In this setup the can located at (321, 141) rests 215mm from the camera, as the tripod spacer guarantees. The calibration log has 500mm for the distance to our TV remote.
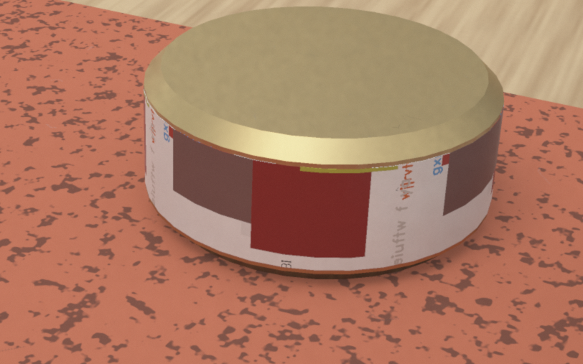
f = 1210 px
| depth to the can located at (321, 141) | 215mm. |
